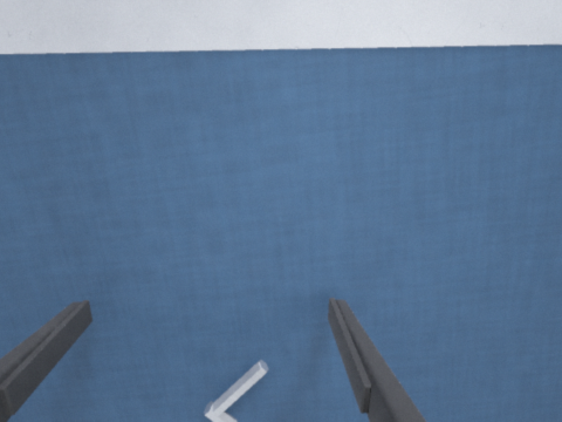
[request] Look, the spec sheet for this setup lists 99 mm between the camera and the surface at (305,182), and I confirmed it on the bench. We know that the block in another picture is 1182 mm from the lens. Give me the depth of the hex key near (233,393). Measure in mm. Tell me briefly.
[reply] Depth: 112 mm.
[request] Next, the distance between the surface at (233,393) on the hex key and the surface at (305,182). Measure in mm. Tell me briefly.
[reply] 81 mm
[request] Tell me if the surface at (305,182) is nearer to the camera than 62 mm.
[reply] No.
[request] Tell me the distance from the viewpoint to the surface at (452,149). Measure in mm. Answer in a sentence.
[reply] The camera is 99 mm from the surface at (452,149).
